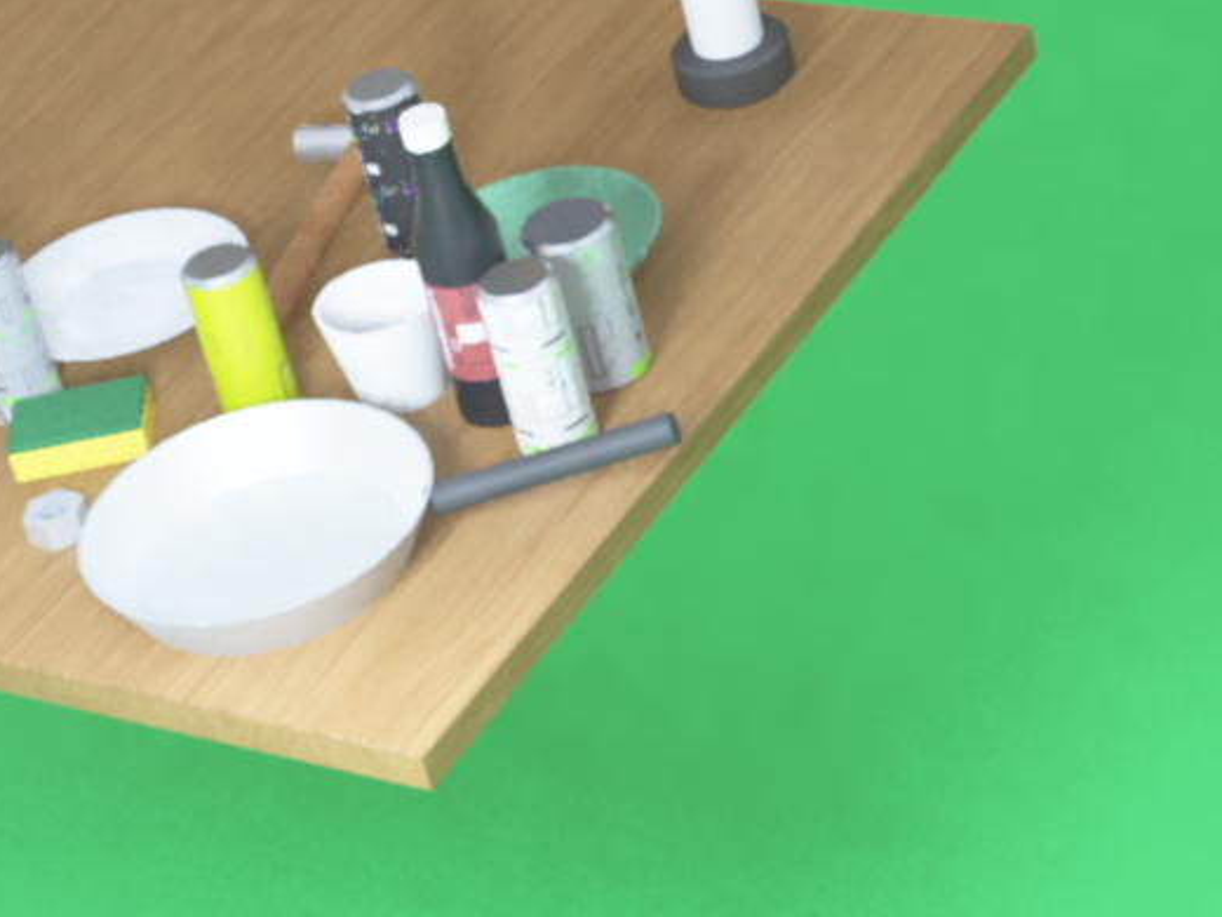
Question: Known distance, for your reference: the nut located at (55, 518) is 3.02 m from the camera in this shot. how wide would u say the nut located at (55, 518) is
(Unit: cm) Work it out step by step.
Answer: Distance = 302.0 cm (as stated)
Opposite edges: (24, 519), (83, 519)
Size in pixels = 83 - 24 = 59 px
Focal length ≈ 4340 px
Real size = distance × size in pixels / focal length = 302.0 × 59 / 4340 = 4.1 cm
